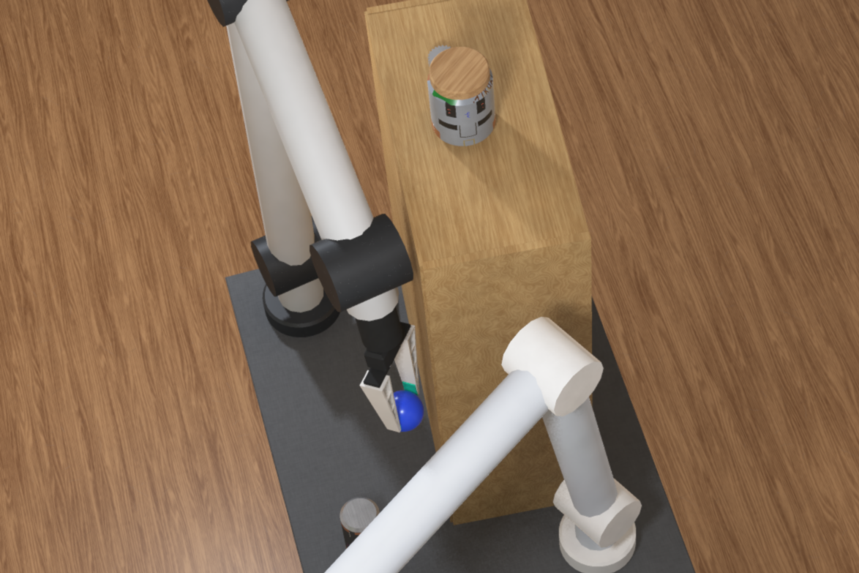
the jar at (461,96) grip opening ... 0.08 metres
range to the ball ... 2.85 metres
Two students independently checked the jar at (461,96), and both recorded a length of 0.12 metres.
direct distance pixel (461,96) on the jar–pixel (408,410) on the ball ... 0.47 metres
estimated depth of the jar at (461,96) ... 2.59 metres
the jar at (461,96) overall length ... 0.12 metres
